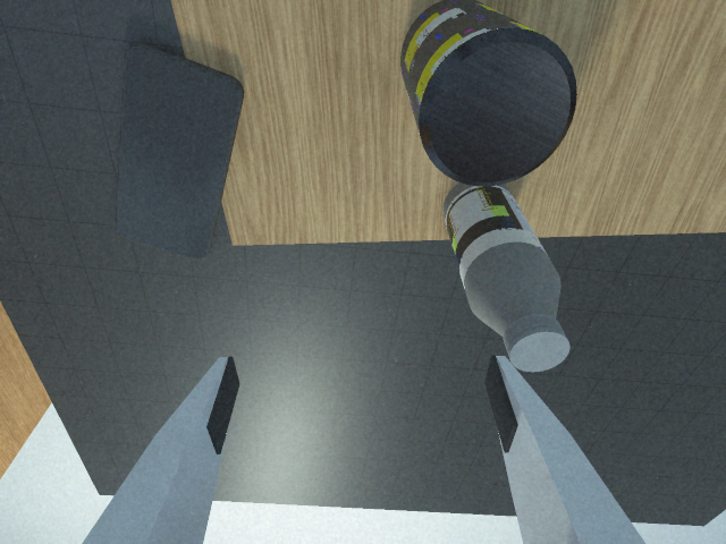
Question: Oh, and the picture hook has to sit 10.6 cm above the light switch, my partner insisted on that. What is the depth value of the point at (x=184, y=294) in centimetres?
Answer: 40 cm

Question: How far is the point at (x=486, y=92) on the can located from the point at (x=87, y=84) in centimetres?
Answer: 26.4 cm

